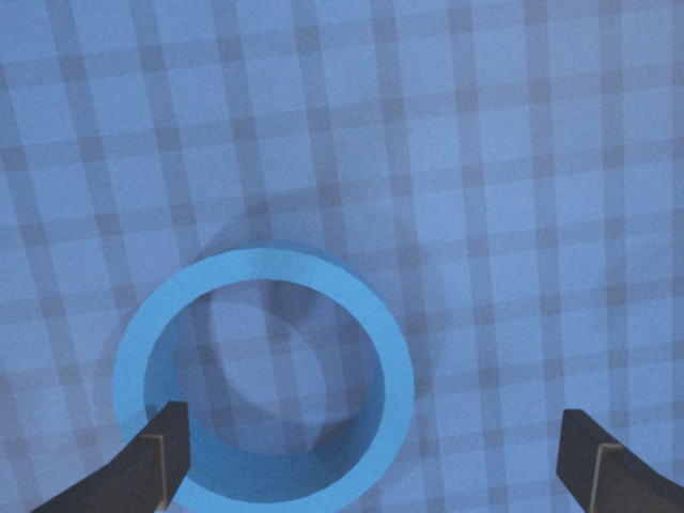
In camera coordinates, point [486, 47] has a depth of 13.1 centimetres.
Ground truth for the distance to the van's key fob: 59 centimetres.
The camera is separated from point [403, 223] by 13.9 centimetres.
